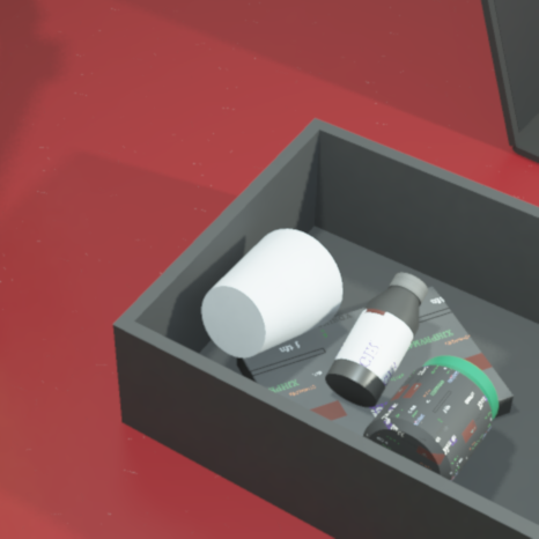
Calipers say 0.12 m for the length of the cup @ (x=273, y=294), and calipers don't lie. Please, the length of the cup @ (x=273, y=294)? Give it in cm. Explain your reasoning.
Real size = 12.0 cm (as stated)
Answer: 12.0 cm
